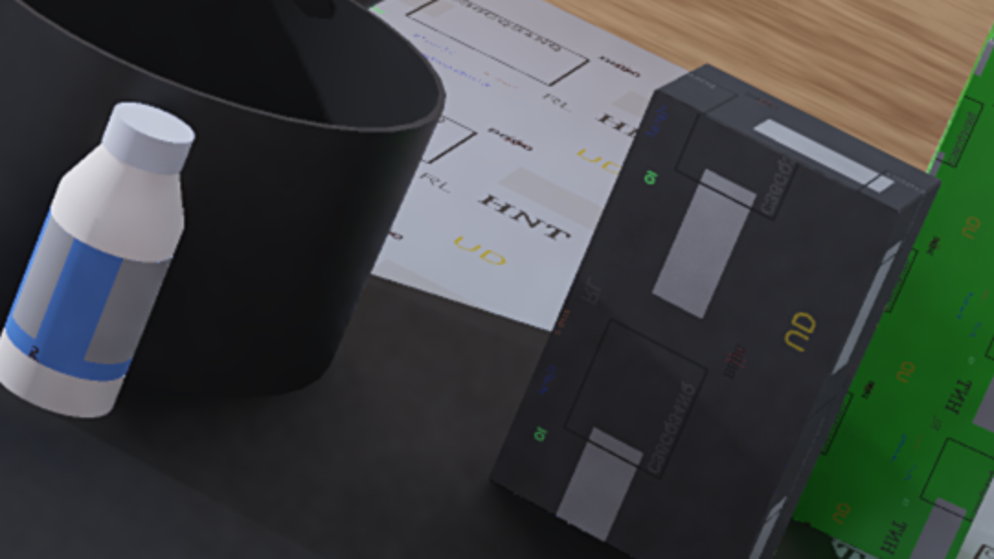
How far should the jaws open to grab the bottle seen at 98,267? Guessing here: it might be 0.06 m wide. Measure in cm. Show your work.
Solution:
Depth: about 144.5 cm
Opposite edges: (41, 235), (160, 281)
Apparent size = sqrt((160 - 41)^2 + (281 - 235)^2) = 128 px
Focal length: about 4080 px
Actual size = depth * apparent size / focal length = 144.5 * 128 / 4080 = 4.5 cm
